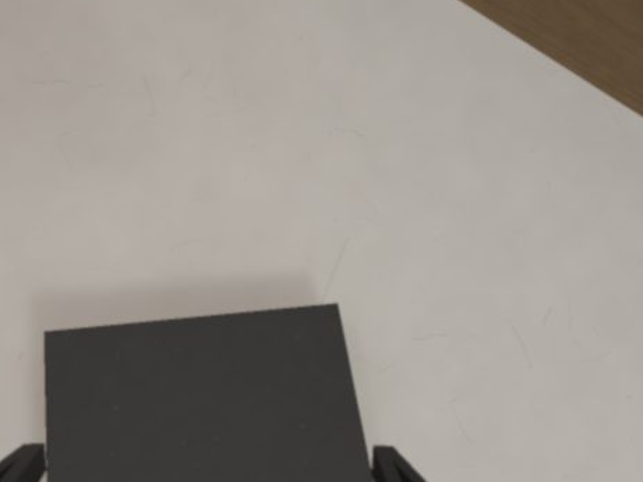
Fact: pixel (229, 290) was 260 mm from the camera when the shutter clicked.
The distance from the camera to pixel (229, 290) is 260 mm.
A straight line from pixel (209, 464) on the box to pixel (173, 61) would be 201 mm long.
